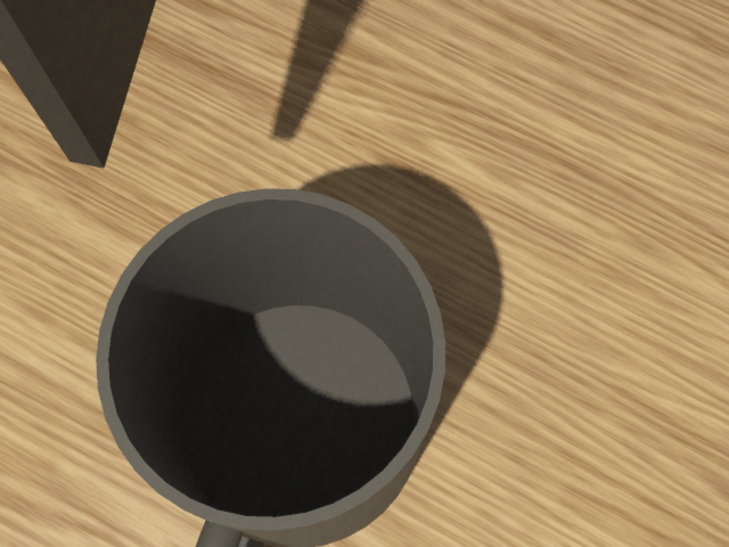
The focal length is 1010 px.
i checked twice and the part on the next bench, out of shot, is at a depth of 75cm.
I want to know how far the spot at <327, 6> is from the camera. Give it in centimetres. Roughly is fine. 39
